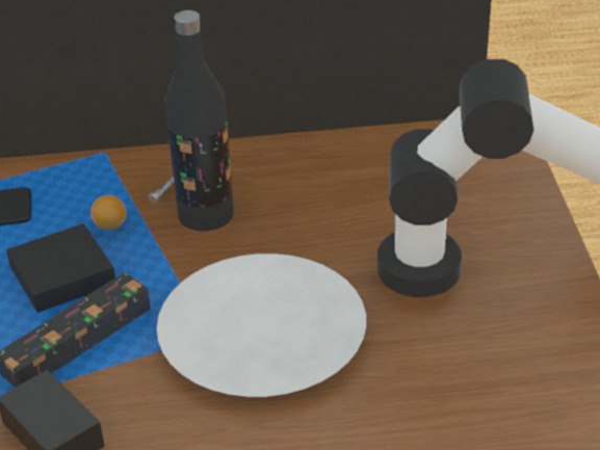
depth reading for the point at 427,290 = 1.6 m
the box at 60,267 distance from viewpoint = 1.6 m
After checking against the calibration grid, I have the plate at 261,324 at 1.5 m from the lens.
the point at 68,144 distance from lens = 2.1 m
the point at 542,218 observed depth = 1.6 m
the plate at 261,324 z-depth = 1.5 m
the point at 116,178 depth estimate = 1.7 m
